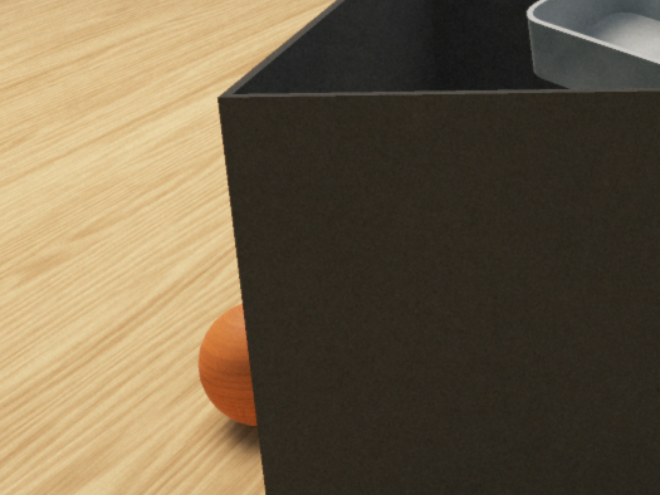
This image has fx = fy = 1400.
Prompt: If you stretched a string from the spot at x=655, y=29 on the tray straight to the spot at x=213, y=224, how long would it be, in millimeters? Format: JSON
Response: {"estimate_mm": 412}

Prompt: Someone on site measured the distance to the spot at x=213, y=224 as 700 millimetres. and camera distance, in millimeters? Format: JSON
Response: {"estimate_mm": 700}

